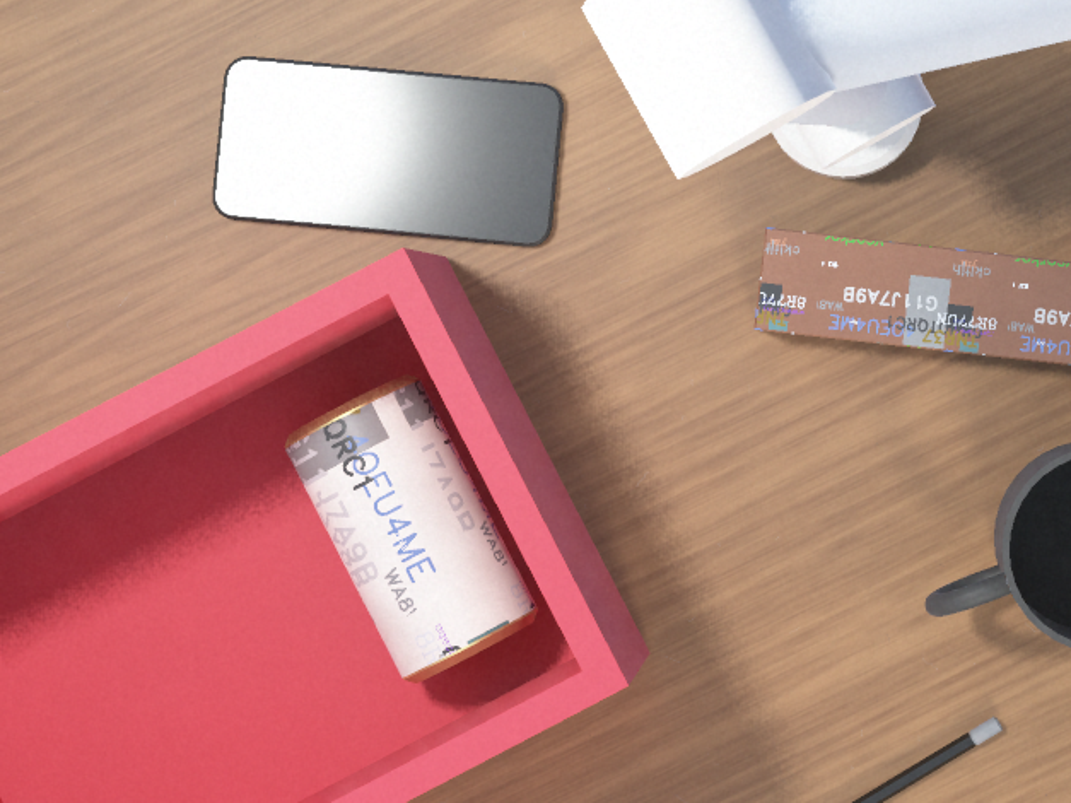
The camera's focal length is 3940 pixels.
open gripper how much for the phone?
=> 0.07 m
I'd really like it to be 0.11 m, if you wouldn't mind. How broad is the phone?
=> 0.07 m
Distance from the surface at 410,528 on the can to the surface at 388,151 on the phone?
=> 0.18 m
